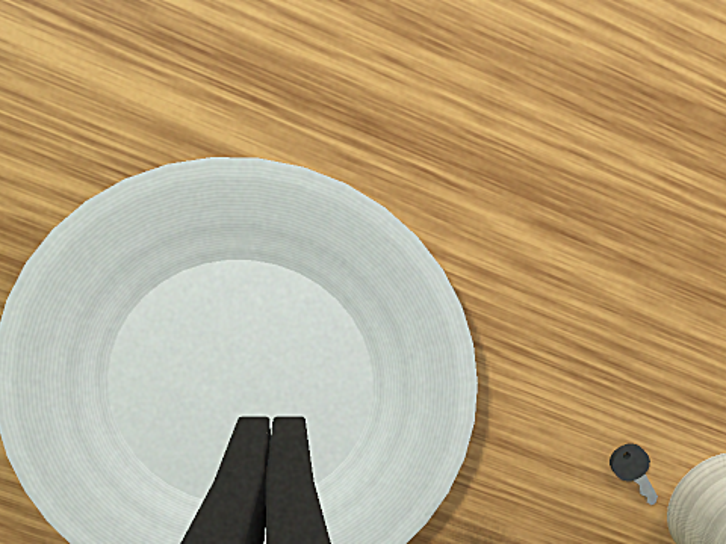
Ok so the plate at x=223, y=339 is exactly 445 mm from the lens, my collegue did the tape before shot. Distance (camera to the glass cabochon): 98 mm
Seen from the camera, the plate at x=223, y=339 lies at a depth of 445 mm.
